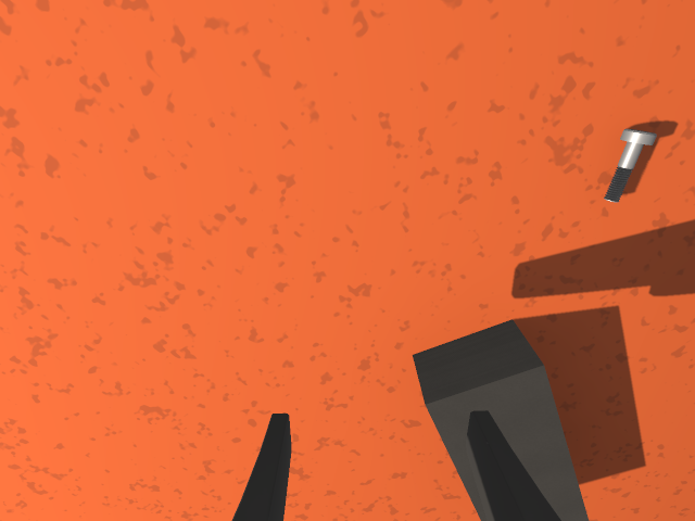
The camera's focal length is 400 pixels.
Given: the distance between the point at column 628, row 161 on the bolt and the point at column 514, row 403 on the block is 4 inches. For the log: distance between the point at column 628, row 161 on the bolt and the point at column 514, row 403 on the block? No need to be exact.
4 inches.
